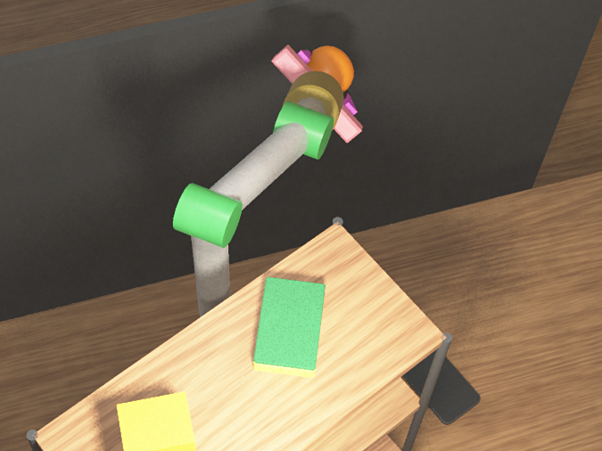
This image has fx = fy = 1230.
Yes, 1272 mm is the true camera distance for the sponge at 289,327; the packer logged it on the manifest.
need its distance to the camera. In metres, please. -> 1.272 m
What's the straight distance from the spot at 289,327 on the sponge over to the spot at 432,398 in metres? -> approx. 0.662 m
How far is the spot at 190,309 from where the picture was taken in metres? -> approx. 1.943 m
